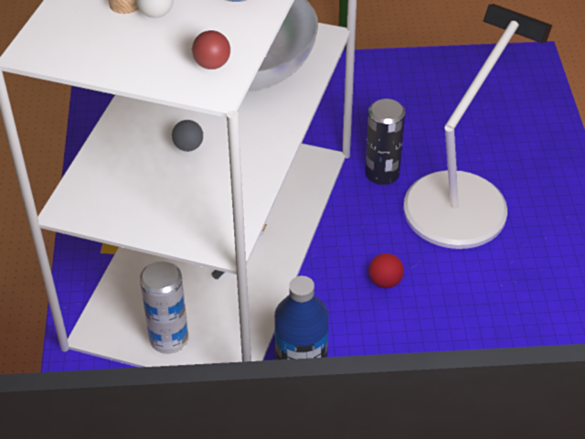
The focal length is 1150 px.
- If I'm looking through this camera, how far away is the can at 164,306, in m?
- Approximately 1.45 m.
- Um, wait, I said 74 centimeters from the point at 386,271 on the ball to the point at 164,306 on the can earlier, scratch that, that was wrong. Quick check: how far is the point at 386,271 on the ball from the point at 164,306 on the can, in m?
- Approximately 0.32 m.
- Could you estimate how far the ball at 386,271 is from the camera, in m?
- Approximately 1.58 m.
